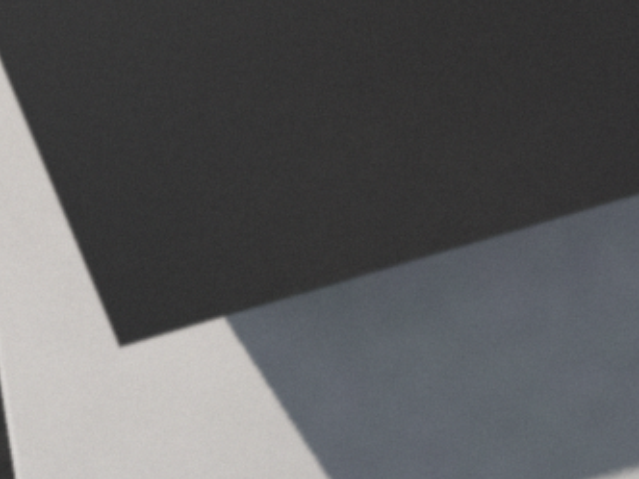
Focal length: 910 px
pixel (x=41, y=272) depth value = 162 mm
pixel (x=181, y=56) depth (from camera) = 111 mm
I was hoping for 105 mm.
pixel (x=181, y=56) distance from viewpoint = 111 mm
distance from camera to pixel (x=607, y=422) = 159 mm
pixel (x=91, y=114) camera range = 114 mm
